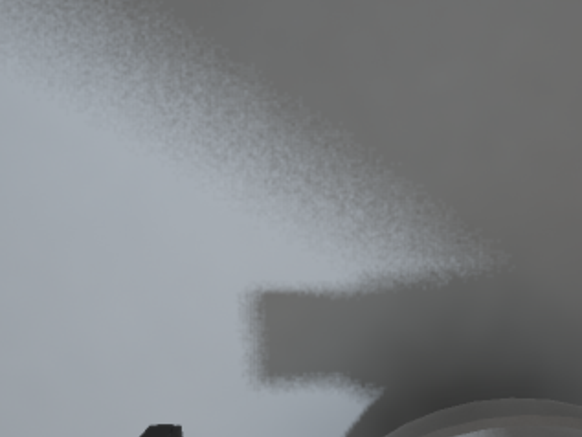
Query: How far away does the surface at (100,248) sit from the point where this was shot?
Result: Around 7.1 inches.
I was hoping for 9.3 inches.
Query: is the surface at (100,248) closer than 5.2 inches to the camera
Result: No.
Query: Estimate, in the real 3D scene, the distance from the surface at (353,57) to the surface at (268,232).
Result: Around 2 inches.
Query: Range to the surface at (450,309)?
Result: Around 7.1 inches.
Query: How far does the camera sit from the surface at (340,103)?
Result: Around 6.3 inches.
